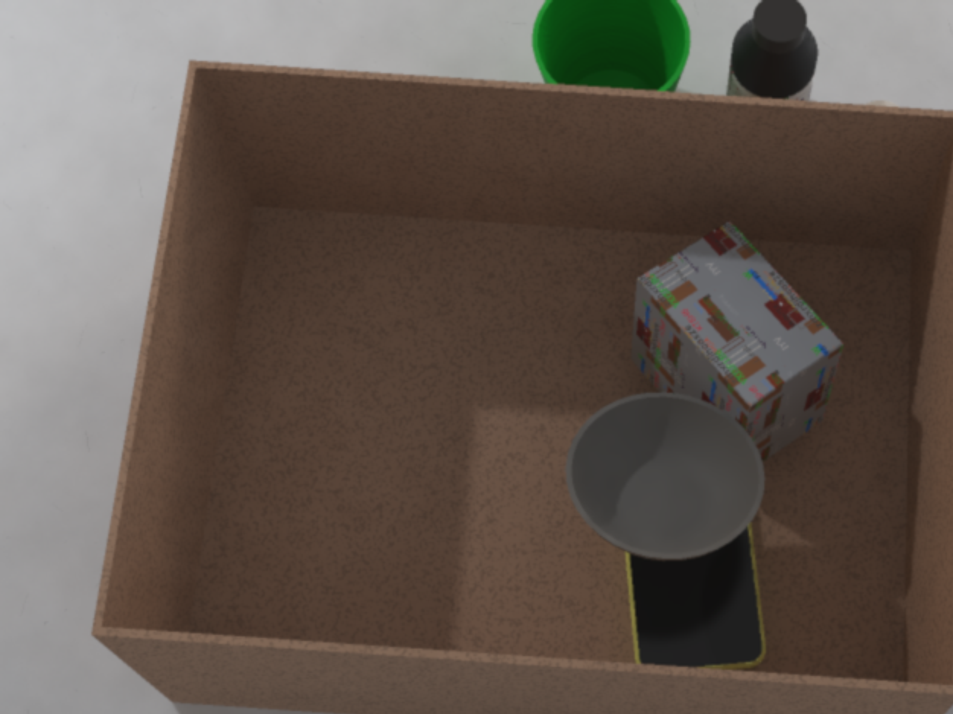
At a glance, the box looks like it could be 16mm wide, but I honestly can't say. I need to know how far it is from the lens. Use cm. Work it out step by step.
Physical span: about 8.5 cm
Edges: (681, 393), (792, 291)
Apparent span = sqrt((792 - 681)^2 + (393 - 291)^2) = 151 px
Focal length: about 1900 px
Distance from the camera = focal length * physical span / apparent span = 1900 * 8.5 / 151 = 107.0 cm
